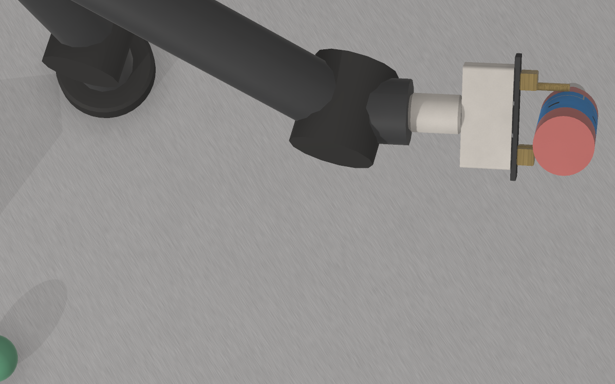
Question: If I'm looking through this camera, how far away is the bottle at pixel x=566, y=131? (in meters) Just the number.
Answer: 1.79

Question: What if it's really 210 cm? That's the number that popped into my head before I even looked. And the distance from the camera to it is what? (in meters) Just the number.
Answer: 1.79

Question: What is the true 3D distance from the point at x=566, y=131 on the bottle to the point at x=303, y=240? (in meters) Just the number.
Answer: 0.52

